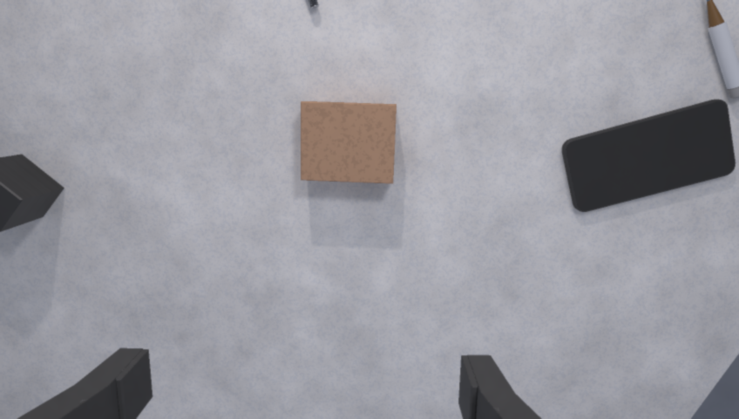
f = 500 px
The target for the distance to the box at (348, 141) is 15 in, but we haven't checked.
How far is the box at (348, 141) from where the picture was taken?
16.8 in

